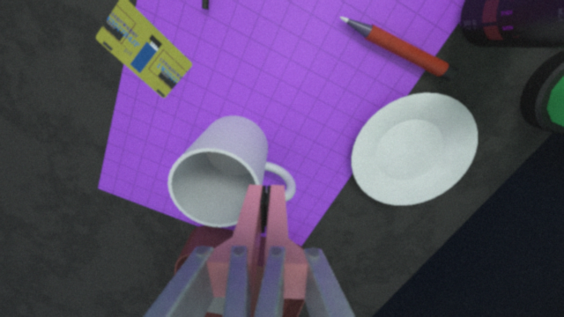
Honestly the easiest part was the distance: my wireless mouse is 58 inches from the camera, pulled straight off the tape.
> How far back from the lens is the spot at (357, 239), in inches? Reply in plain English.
About 14.3 inches.
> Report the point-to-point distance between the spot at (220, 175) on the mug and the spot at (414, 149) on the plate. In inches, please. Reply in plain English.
The distance is about 9.3 inches.
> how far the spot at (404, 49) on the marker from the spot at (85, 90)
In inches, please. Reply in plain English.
Just about 13.6 inches.
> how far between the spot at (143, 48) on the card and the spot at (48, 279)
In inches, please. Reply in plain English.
16.9 inches
